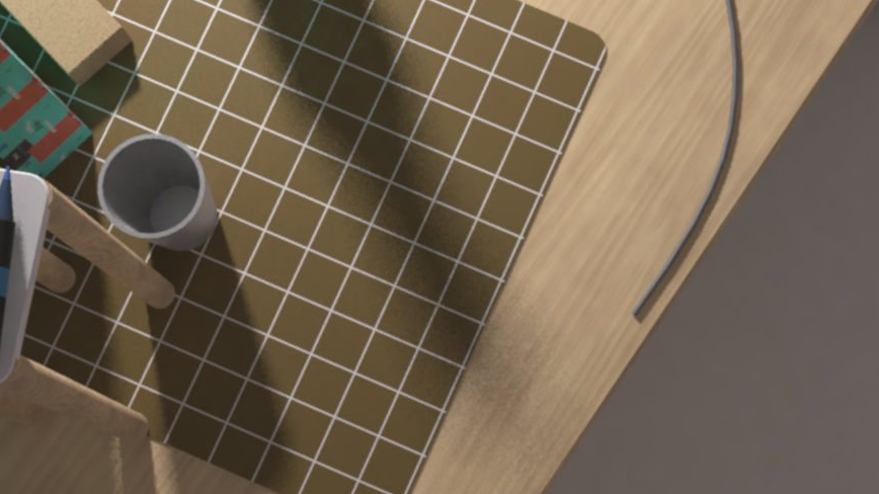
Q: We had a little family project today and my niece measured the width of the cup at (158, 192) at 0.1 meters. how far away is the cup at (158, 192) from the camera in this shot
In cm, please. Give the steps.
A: True size ≈ 10.0 cm (given)
Opposite edges: (101, 168), (215, 209)
Size in pixels = √((215 − 101)² + (209 − 168)²) = 121 px
Focal length ≈ 2030 px
Distance from the camera = focal length × true size ÷ size in pixels = 2030 × 10.0 ÷ 121 = 167.8 cm
